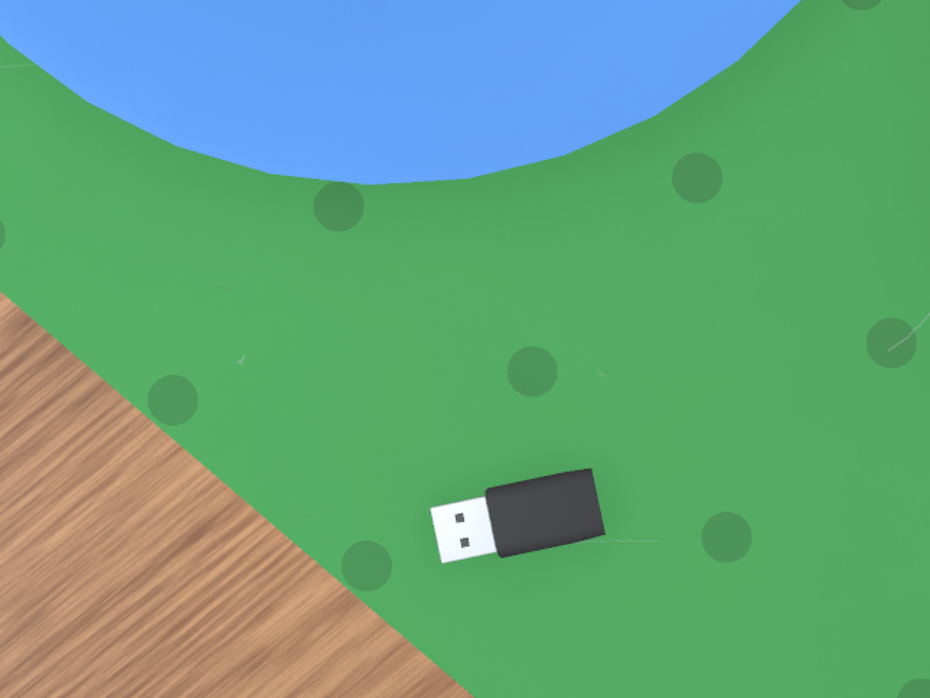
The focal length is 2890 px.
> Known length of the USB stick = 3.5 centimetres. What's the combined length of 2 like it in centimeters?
7
